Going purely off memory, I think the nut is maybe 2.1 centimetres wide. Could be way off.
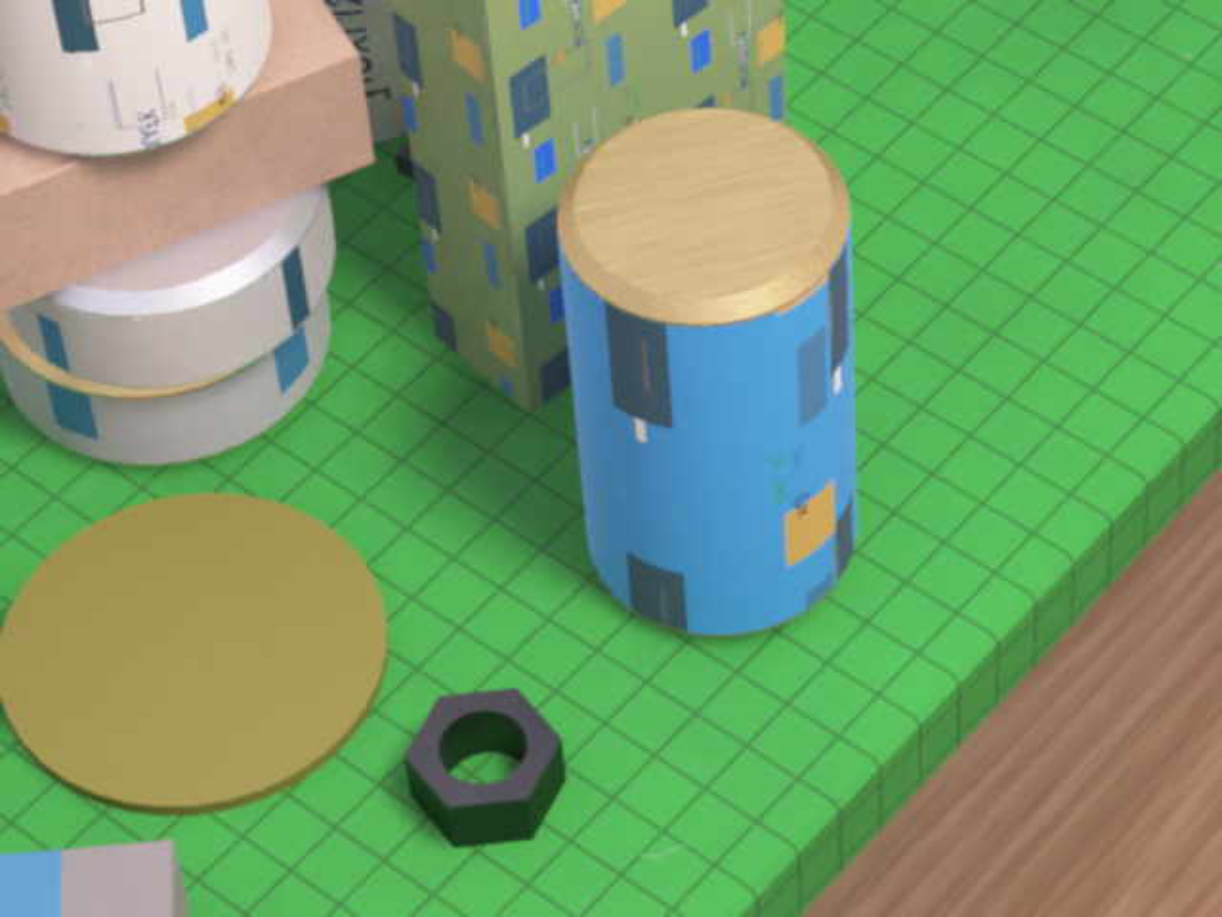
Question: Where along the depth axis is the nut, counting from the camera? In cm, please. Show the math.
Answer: Physical size ≈ 3.6 cm
Endpoints: (408, 776), (561, 759)
Apparent size = √((561 − 408)² + (776 − 759)²) = 154 px
Focal length ≈ 4280 px
Depth = focal length × physical size / apparent size = 4280 × 3.6 / 154 = 100.1 cm
